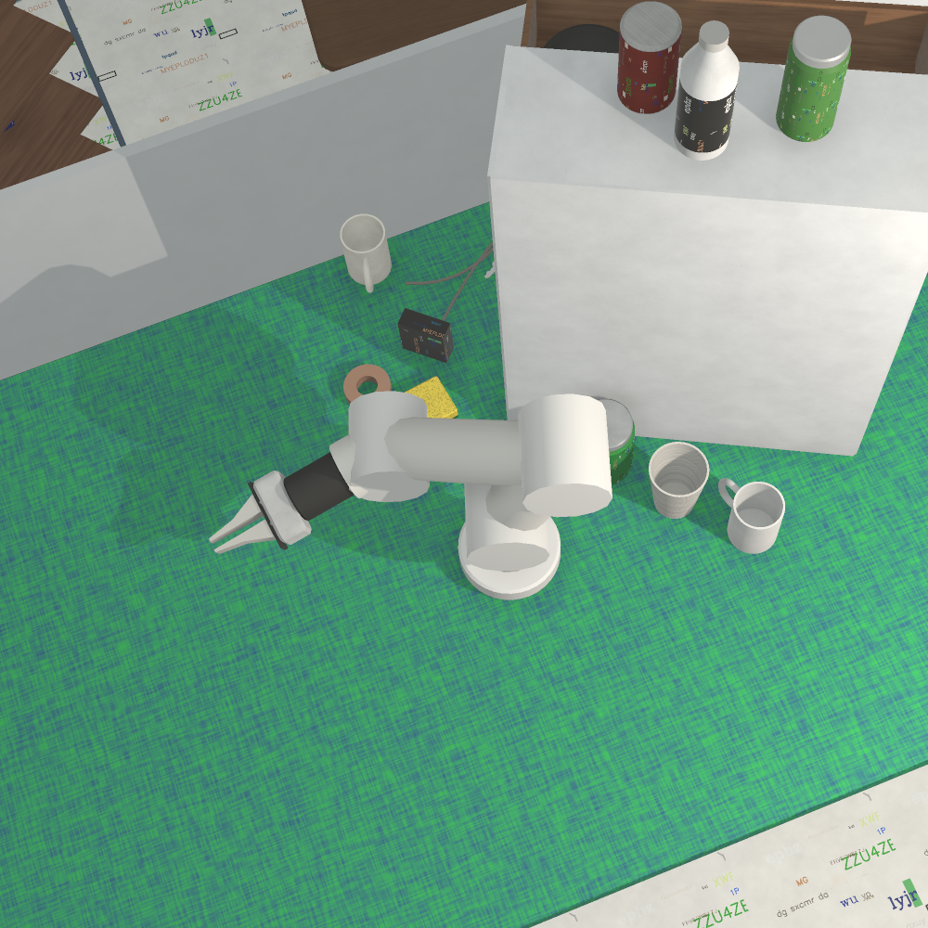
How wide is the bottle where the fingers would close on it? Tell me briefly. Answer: About 6 cm.
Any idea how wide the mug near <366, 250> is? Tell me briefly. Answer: Around 7 cm, I'd say.
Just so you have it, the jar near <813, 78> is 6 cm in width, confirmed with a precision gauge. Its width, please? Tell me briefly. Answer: 6 cm
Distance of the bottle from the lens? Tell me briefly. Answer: Depth: 170 cm.
